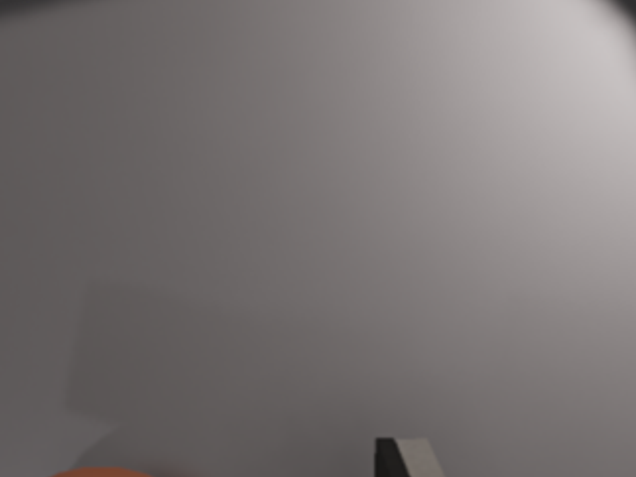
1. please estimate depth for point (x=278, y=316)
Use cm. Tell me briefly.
The depth is 21.2 cm.
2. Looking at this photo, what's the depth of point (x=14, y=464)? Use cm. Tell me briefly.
Maybe 20.7 cm.
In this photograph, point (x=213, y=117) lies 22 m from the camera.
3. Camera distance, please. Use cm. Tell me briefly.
It looks closer to 22 cm, so I'd double-check that 22 m.
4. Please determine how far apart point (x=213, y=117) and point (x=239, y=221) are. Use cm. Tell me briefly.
2.2 cm or so.
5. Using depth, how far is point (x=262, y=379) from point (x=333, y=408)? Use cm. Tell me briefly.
About 1.4 cm.
